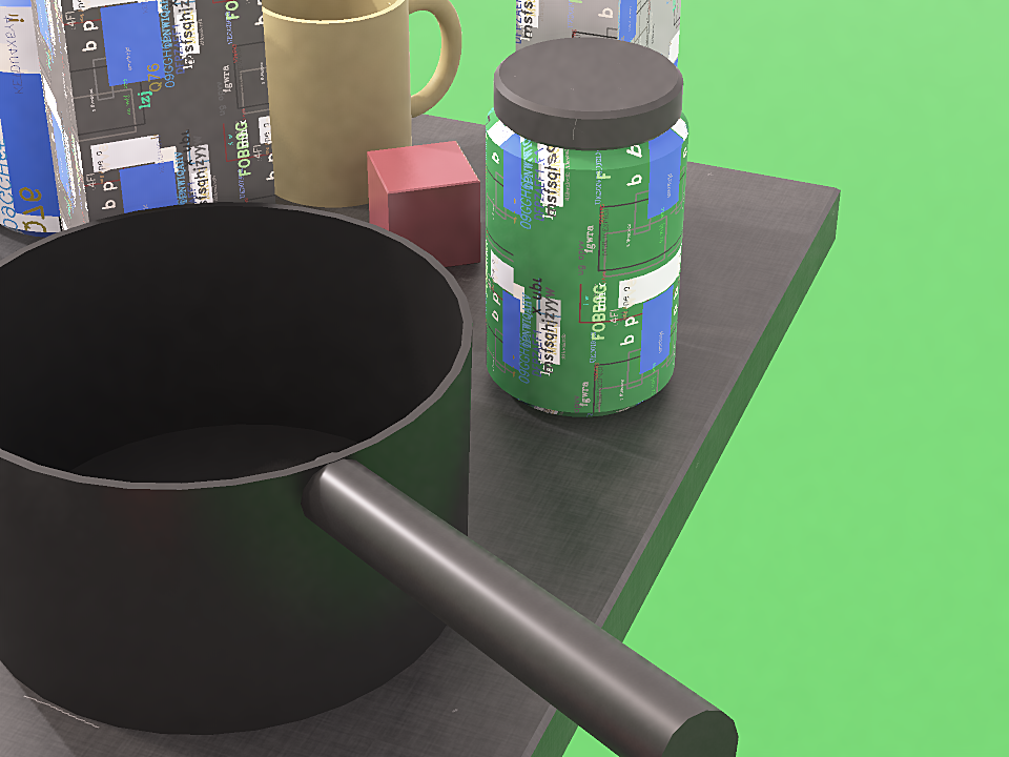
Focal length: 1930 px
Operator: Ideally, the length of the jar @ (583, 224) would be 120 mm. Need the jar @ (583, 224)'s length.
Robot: 141 mm.
